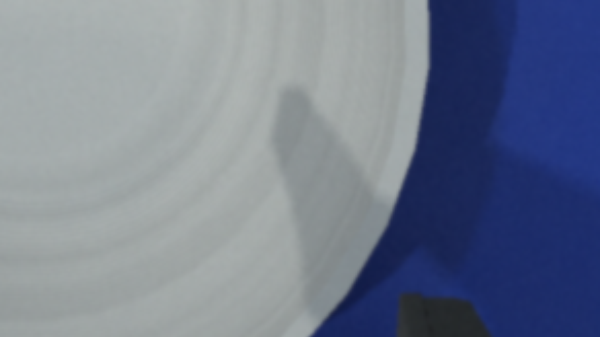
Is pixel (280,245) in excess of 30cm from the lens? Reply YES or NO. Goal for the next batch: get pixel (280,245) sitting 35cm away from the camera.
NO

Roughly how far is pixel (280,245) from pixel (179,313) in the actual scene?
2cm

